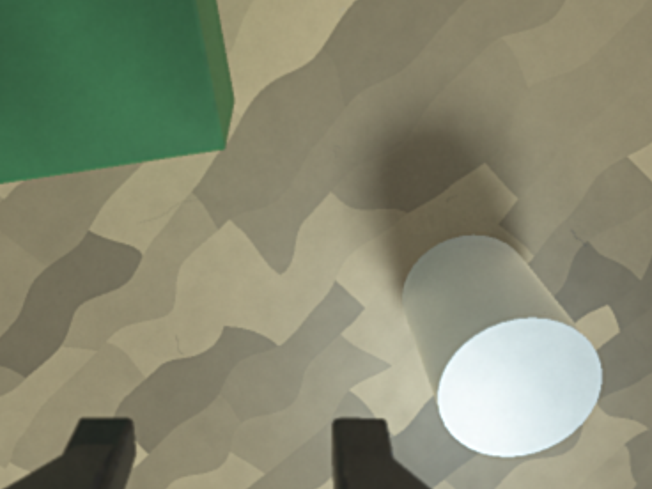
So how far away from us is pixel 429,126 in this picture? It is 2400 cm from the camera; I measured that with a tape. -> About 19.1 cm, going by the photo. Is 2400 cm a typo?
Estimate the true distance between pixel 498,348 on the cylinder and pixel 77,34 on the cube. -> Roughly 11.1 cm
